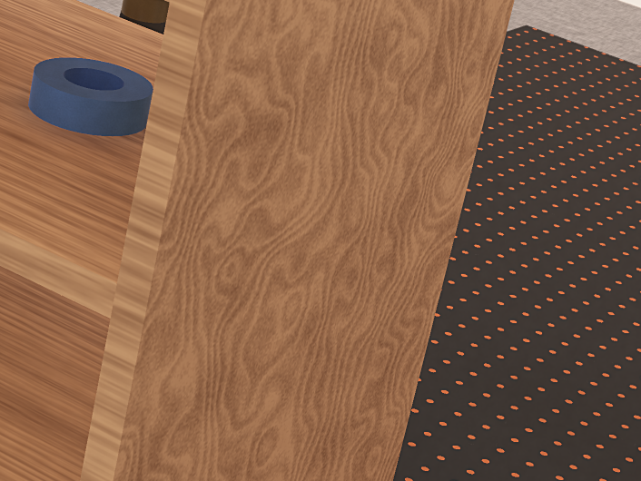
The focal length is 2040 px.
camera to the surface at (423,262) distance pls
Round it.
44 inches

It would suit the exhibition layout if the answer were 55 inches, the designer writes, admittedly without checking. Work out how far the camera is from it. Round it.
44 inches

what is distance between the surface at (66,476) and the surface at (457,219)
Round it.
11 inches

